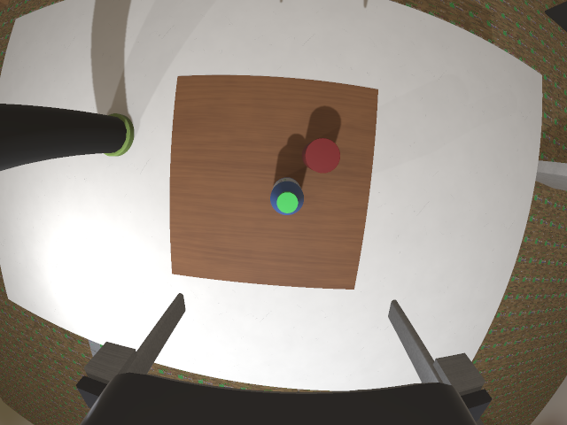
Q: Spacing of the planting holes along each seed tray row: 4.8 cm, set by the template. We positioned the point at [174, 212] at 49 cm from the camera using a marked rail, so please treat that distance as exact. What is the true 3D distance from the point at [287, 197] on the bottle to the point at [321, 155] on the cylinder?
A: ~8.4 cm
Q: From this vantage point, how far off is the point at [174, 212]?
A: 49 cm
